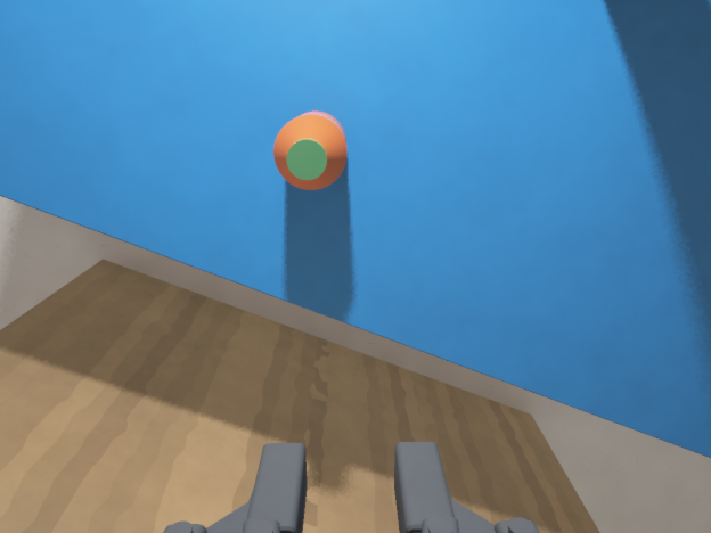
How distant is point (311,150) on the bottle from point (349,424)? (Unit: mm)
755 mm
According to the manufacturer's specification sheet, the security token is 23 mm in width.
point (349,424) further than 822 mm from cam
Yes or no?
yes
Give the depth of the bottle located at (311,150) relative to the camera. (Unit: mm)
398 mm
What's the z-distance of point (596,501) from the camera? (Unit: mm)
1519 mm
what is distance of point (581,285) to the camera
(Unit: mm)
595 mm
